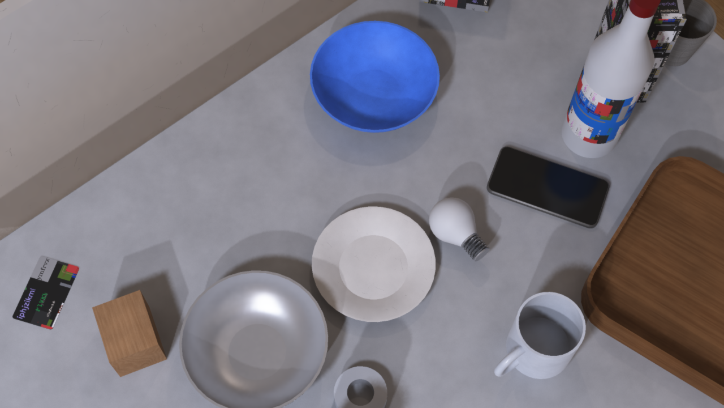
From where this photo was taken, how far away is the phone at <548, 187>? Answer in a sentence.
It's roughly 1.34 m from the lens.

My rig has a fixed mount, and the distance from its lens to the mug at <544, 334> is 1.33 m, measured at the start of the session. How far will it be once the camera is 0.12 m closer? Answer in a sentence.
That comes to 1.21 m.

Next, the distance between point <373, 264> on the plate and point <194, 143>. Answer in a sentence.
It comes to 0.31 m.

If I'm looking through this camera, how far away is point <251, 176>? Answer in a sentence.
The camera is 1.43 m from point <251, 176>.

